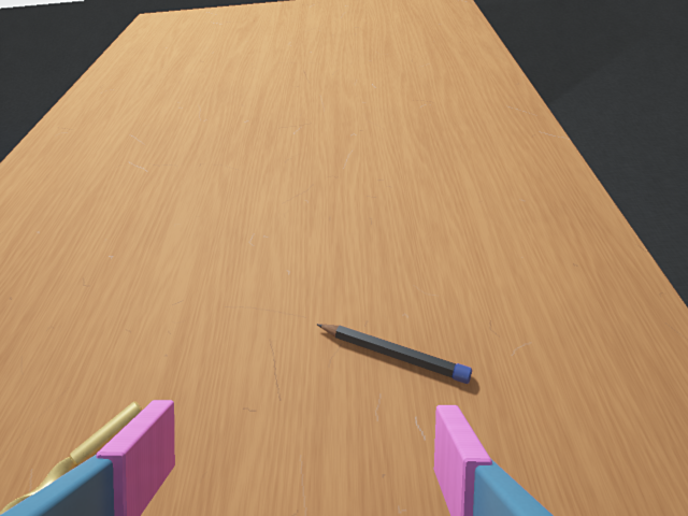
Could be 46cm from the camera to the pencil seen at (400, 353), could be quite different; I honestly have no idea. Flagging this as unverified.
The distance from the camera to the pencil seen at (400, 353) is 23cm.
